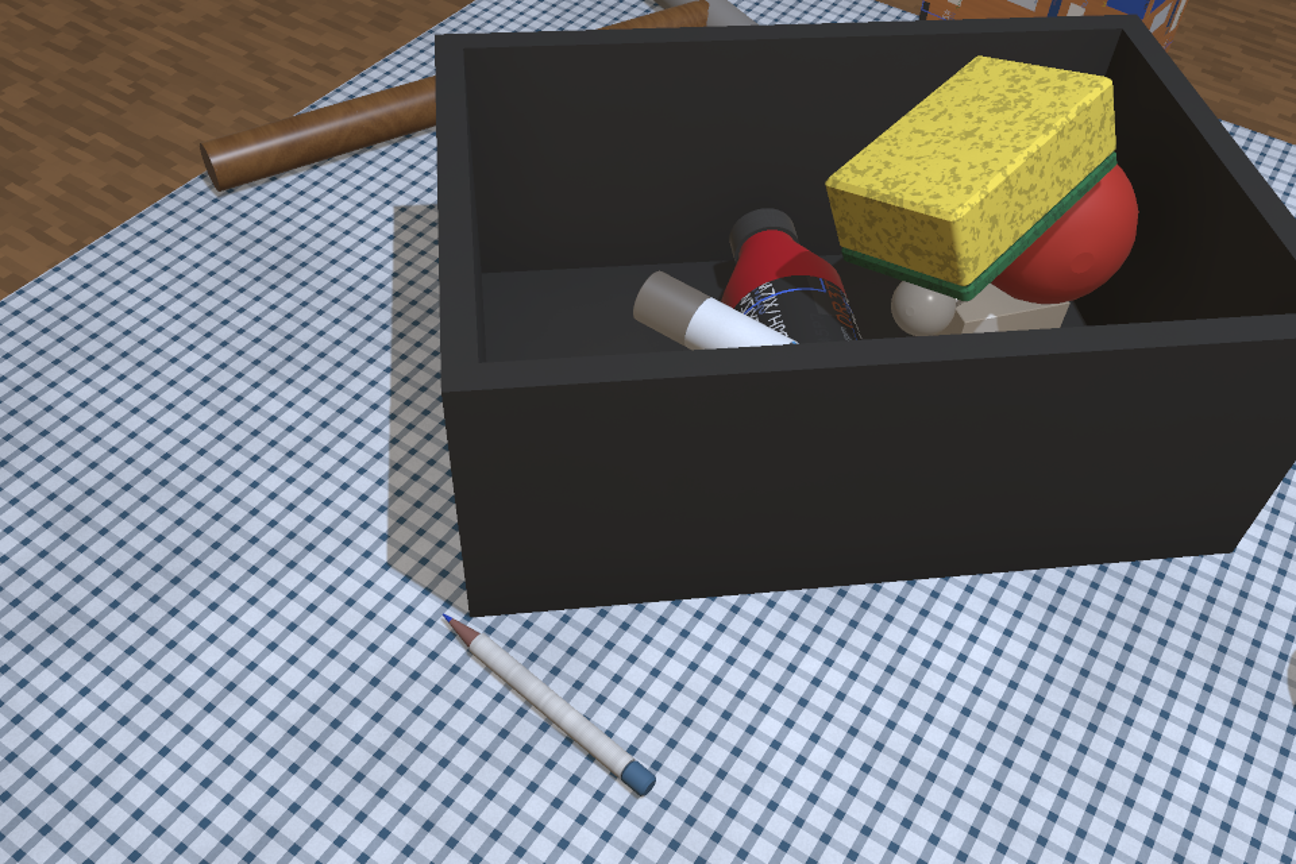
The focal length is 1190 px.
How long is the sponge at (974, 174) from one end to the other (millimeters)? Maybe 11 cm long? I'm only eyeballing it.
105
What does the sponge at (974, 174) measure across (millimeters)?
69
